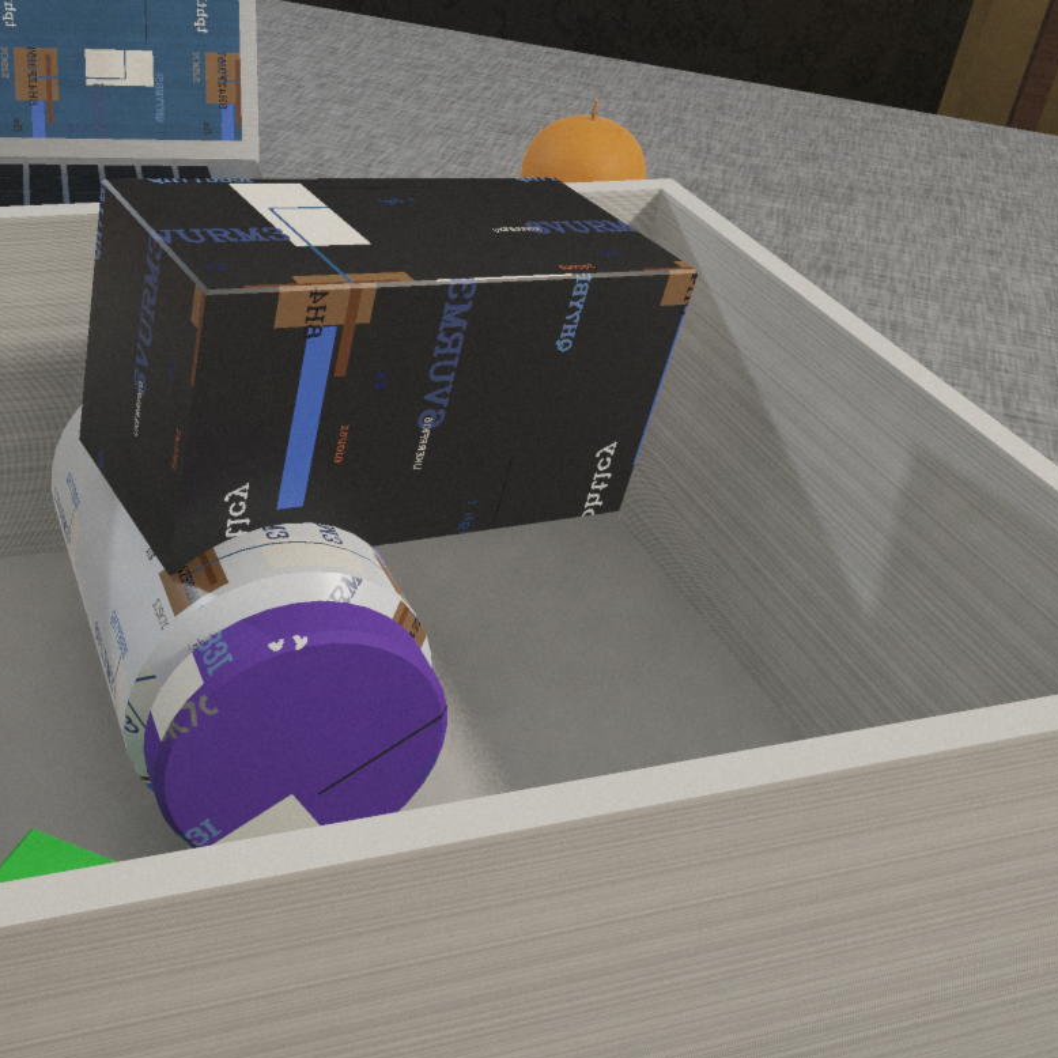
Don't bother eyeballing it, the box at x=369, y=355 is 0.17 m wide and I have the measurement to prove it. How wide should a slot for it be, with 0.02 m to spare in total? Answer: 0.19 m.
